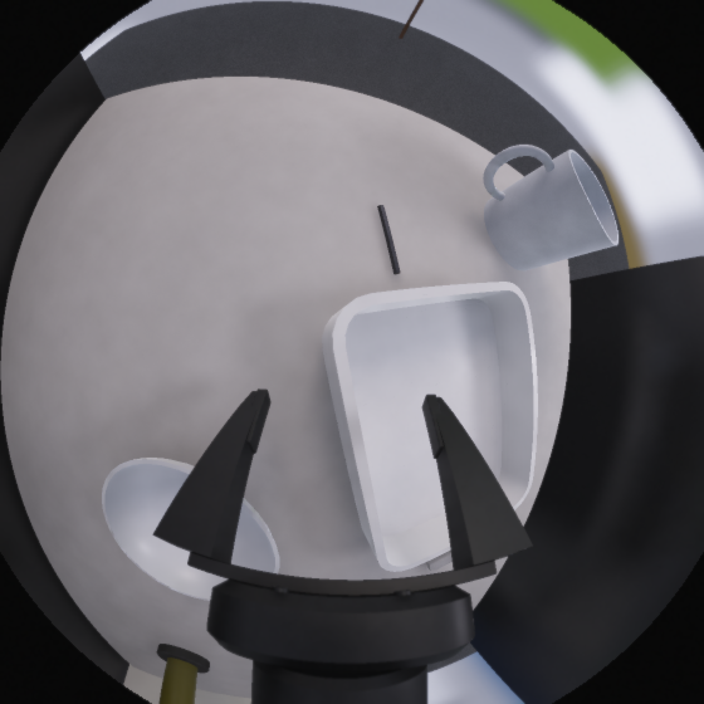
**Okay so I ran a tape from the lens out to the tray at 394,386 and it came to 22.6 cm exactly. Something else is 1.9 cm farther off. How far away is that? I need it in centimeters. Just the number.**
24.5

